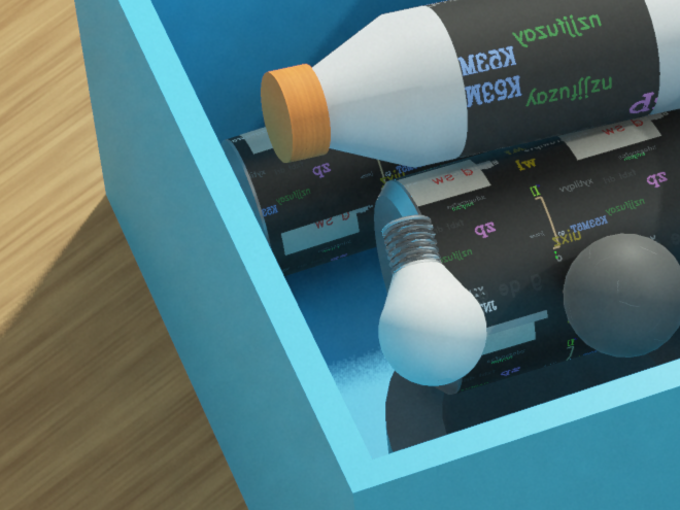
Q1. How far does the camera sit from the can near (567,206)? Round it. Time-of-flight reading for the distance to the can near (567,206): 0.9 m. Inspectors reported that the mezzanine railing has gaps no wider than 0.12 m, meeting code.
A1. 0.9 m.

